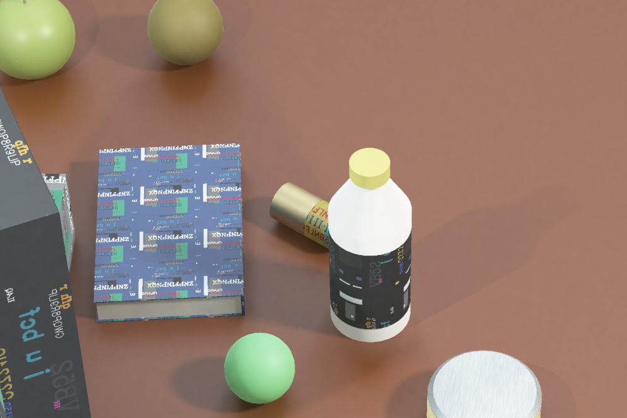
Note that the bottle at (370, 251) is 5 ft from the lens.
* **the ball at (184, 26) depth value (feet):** 6
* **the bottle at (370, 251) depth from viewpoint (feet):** 5
